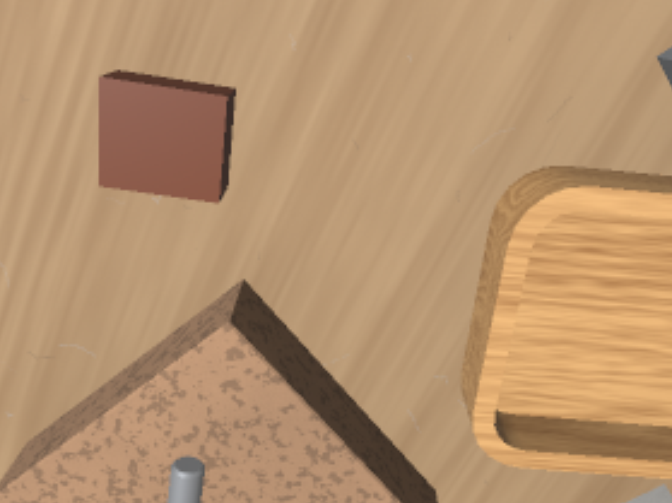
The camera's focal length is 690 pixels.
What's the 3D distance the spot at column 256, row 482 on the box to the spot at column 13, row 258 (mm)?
107 millimeters
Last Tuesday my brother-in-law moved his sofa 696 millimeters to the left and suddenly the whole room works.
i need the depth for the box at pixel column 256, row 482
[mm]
215 millimeters
